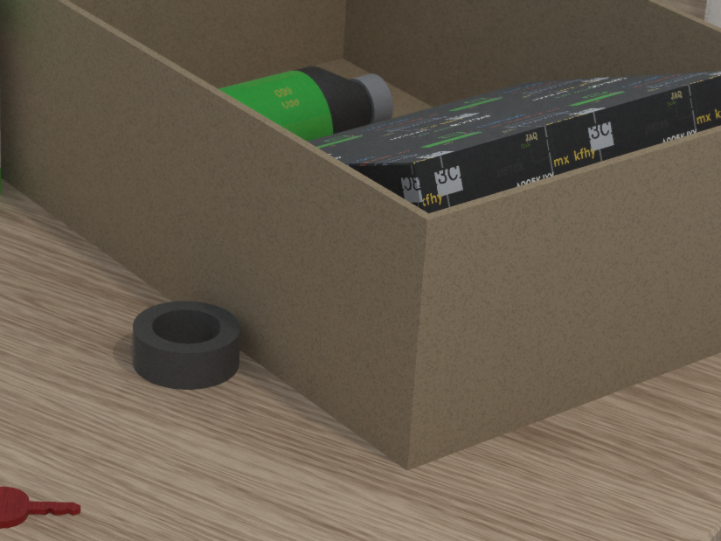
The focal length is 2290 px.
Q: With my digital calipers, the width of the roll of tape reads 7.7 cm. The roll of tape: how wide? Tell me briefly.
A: 7.7 cm wide.
